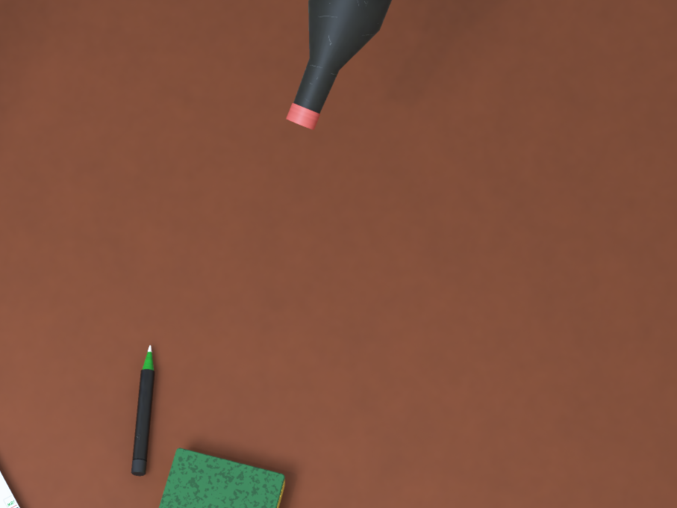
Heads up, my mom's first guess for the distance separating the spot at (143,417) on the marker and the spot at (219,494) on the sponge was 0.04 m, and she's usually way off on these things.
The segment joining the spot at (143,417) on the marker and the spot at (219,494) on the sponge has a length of 0.12 m.
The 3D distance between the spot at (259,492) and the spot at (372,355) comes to 0.2 m.
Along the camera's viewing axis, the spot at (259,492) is 1.8 m out.
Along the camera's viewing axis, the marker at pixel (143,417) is 1.85 m out.
